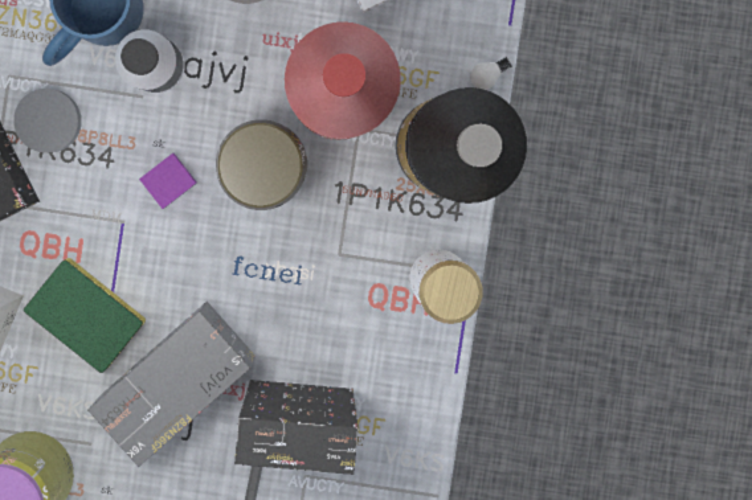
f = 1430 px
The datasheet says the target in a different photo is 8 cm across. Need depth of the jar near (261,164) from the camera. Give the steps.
True size ≈ 7.6 cm
Endpoints: (216, 164), (306, 164)
Apparent size = 306 − 216 = 90 px
Depth = focal length × true size / apparent size = 1430 × 7.6 / 90 = 120.8 cm
